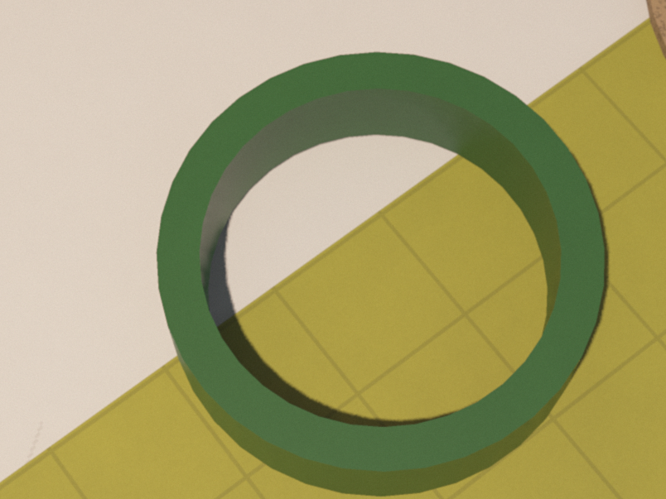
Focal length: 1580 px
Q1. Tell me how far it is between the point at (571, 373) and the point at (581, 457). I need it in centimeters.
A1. 2.5 cm

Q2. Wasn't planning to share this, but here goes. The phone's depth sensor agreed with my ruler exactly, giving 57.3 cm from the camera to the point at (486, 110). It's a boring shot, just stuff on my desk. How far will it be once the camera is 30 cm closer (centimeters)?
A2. 27.3 cm

